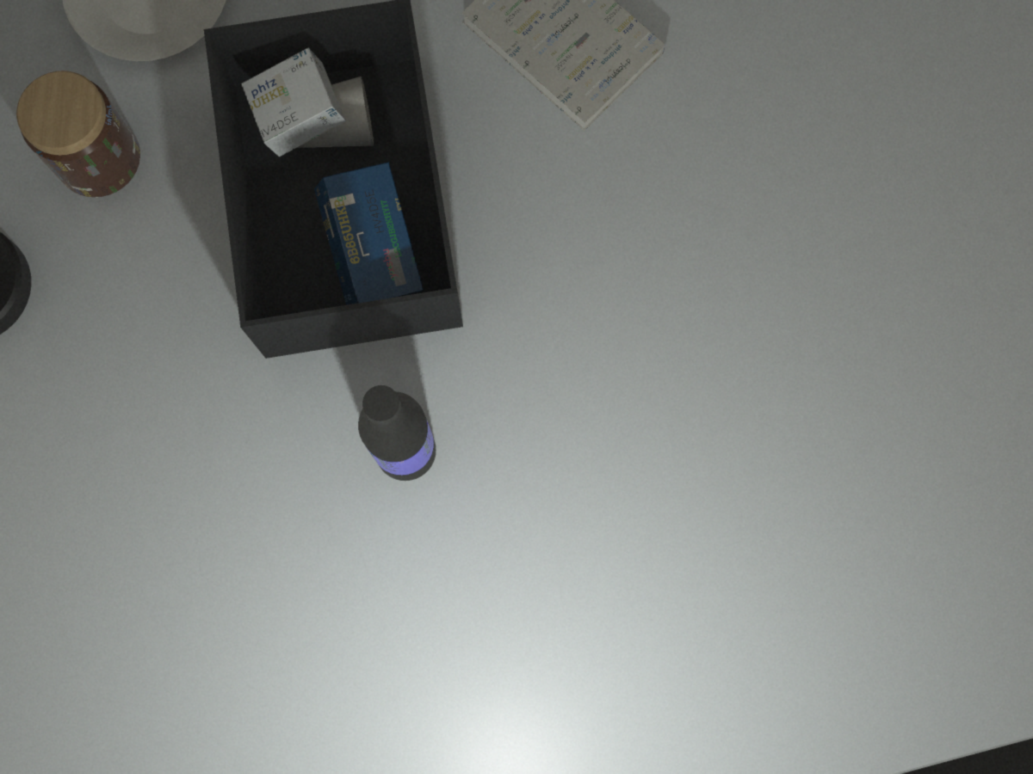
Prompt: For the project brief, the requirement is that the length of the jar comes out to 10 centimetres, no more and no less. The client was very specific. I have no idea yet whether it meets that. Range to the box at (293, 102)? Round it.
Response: around 125 centimetres

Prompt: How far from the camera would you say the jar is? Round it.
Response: around 123 centimetres

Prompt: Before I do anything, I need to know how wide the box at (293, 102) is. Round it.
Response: around 8 centimetres

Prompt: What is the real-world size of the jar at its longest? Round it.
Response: around 13 centimetres

